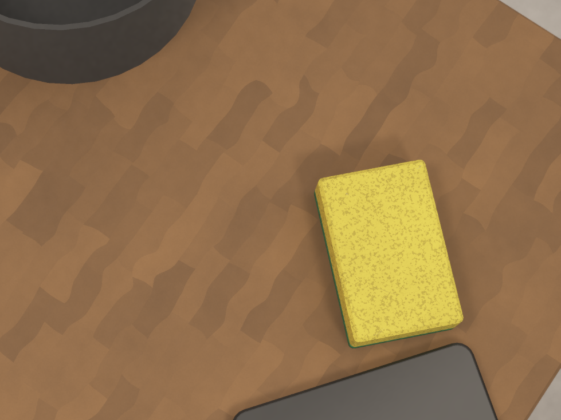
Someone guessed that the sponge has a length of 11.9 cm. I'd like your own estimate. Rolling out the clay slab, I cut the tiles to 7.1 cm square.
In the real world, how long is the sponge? Around 9.8 cm, longest side.
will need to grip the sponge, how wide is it Somewhere near 6.5 cm.
